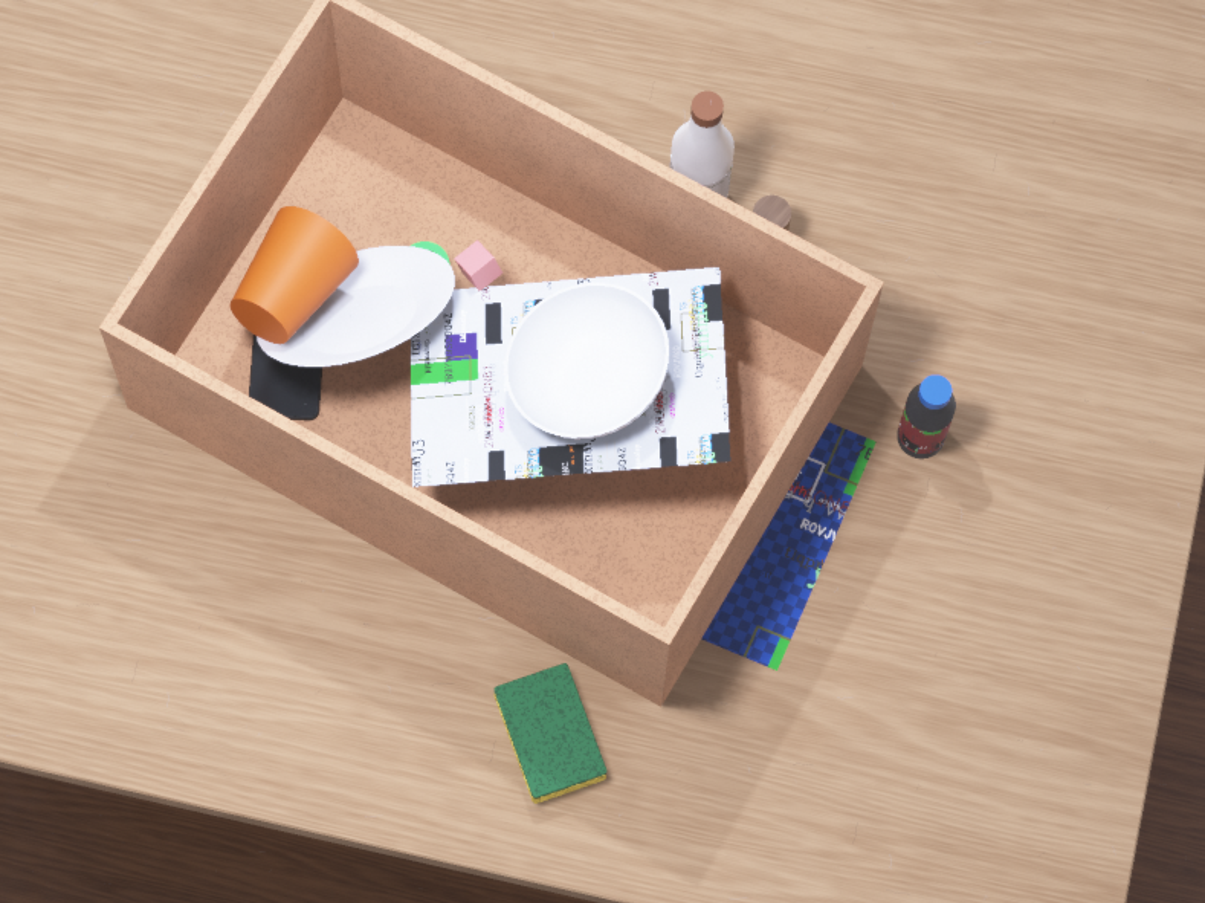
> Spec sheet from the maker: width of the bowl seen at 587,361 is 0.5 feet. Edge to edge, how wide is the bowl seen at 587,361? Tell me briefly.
0.5 feet
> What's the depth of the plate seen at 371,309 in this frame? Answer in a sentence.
It's 10.7 feet away.
